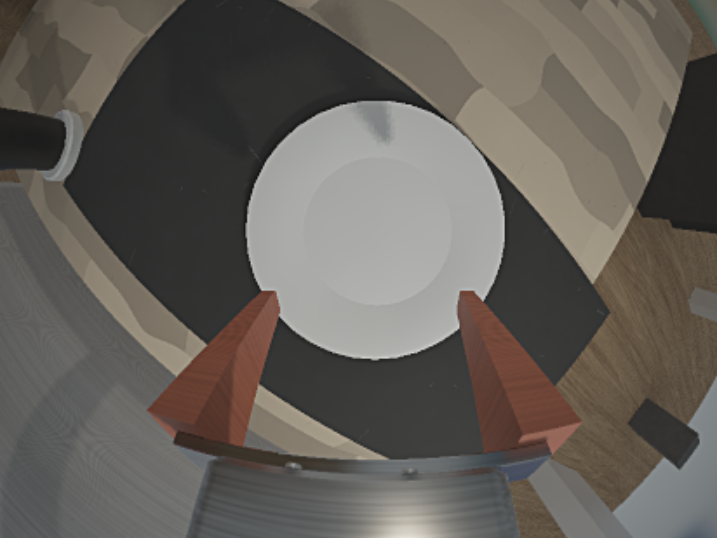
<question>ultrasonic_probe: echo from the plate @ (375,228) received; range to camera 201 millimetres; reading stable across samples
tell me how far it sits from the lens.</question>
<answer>201 millimetres</answer>
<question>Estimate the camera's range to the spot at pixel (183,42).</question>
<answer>about 171 millimetres</answer>
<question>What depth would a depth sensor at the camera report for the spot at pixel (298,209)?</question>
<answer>about 196 millimetres</answer>
